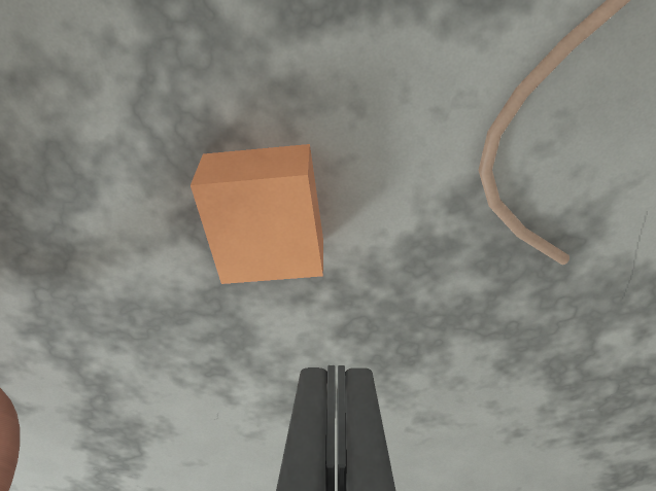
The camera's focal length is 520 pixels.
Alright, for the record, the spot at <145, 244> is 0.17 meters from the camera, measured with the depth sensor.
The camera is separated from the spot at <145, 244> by 0.17 meters.
